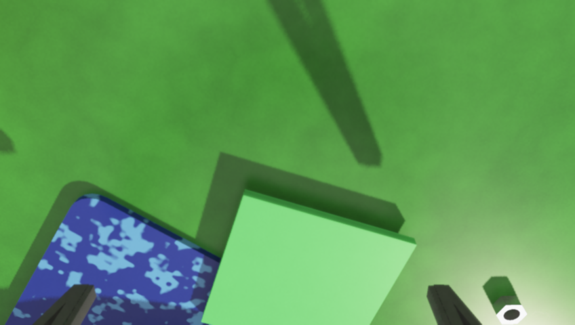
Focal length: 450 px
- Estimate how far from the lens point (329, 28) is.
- 126 mm
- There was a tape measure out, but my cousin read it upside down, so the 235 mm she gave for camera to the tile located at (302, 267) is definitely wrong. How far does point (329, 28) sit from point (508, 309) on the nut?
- 129 mm
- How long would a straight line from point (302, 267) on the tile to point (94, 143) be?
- 81 mm
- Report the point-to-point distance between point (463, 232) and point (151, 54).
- 118 mm
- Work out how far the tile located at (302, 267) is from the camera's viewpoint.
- 159 mm
